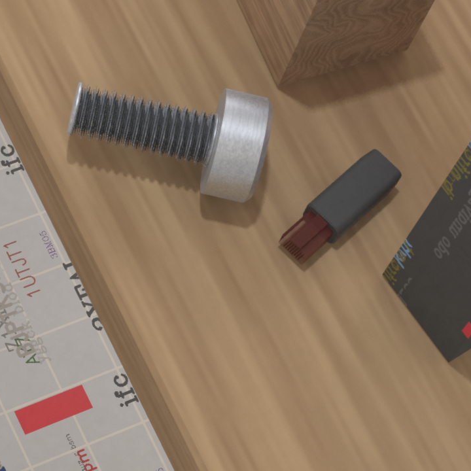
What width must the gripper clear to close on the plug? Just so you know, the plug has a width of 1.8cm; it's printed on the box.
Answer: 1.8cm
